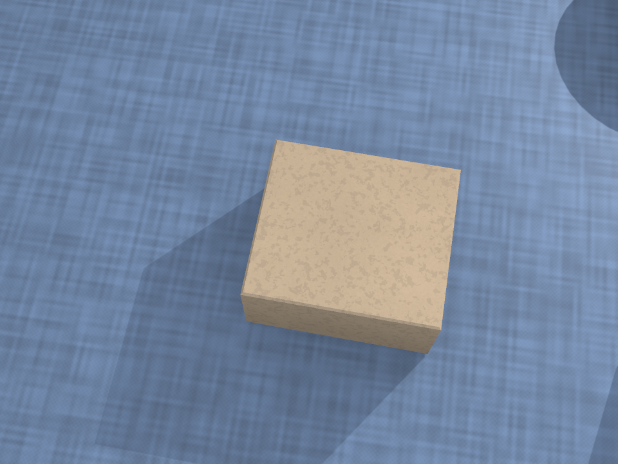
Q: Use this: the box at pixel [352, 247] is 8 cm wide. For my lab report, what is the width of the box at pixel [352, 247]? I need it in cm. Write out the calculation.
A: Actual size = 8.0 cm (your figure)
Answer: 8.0 cm
